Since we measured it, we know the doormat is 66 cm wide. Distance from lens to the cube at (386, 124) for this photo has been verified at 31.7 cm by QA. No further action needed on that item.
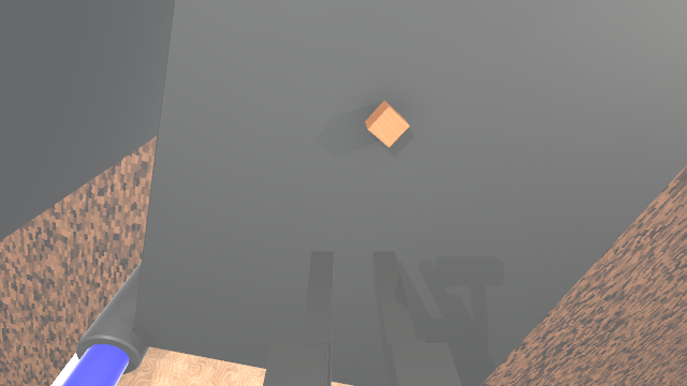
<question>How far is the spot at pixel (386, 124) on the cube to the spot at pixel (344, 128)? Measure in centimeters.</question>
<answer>5.2</answer>
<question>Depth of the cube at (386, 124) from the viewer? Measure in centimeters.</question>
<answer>31.7</answer>
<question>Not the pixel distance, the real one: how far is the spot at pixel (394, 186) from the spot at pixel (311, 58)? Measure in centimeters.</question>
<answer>16.8</answer>
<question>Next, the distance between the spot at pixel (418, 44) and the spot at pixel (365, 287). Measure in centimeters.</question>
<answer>31.7</answer>
